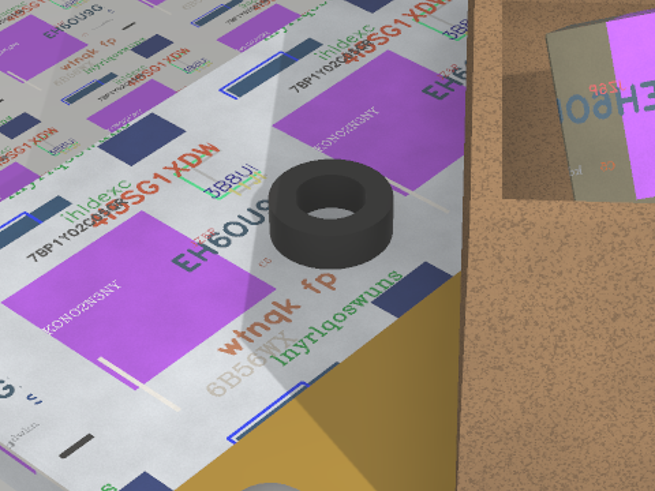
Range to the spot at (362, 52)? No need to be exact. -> About 101 cm
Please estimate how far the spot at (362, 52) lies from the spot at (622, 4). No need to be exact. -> About 14 cm
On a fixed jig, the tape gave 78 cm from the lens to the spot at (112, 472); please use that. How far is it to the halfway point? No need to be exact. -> 39 cm
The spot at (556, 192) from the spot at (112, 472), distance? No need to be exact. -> About 25 cm
